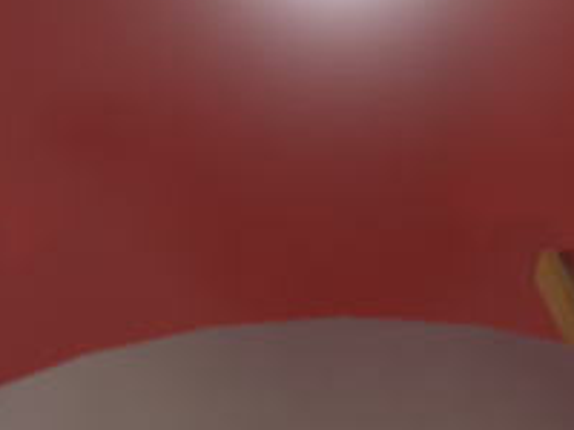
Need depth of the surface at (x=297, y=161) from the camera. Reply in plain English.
I'd estimate 16.2 centimetres.
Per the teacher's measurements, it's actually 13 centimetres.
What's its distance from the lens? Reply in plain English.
That's given as 13 centimetres.
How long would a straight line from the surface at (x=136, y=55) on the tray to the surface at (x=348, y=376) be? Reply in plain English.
I get 8.6 centimetres.
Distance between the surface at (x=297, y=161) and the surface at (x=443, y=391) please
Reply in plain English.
I get 8.4 centimetres.
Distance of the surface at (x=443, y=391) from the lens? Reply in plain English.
It's 4.7 centimetres away.
